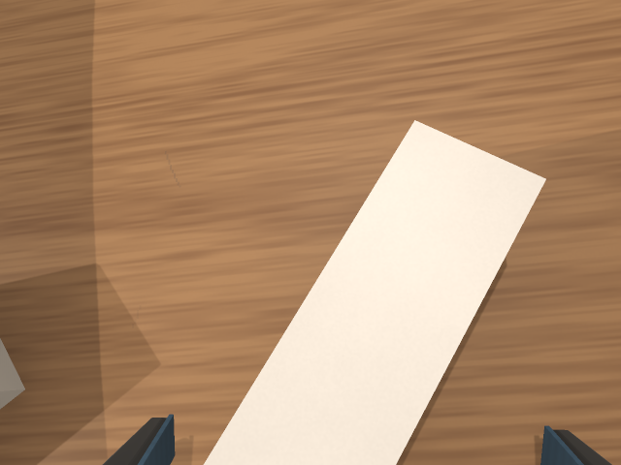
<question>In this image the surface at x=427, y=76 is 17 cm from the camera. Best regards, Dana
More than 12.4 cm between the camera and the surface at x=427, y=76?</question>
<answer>yes</answer>
